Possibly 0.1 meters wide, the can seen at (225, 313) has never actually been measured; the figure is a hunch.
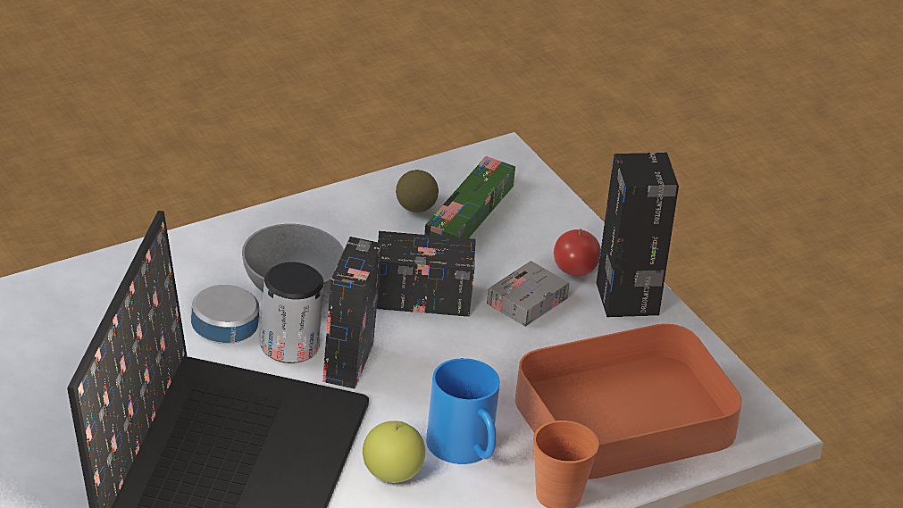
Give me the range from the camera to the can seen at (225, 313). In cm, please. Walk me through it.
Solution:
Real span ≈ 8.4 cm
Edge pixels: (191, 314), (258, 314)
Span in pixels = 258 - 191 = 67 px
Focal length ≈ 3720 px
Distance from the camera = focal length * real span / span in pixels = 3720 * 8.4 / 67 = 466.4 cm
